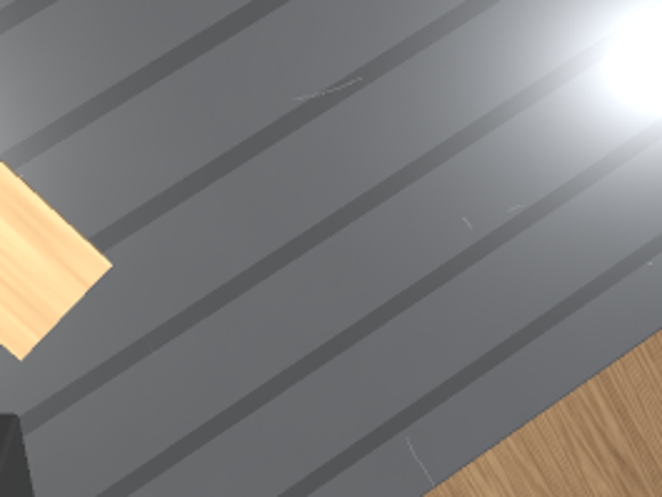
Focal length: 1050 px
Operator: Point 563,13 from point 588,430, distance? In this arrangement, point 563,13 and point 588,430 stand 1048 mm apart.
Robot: 1048 mm.
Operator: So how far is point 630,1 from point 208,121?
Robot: Roughly 146 mm.
